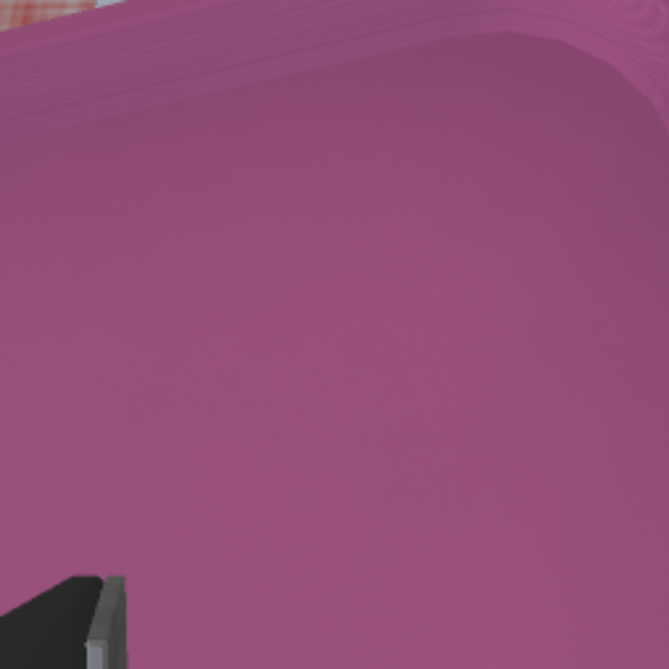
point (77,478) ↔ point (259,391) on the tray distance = 29 millimetres
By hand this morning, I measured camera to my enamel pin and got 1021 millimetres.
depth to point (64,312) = 185 millimetres
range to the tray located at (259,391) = 177 millimetres
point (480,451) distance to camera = 171 millimetres
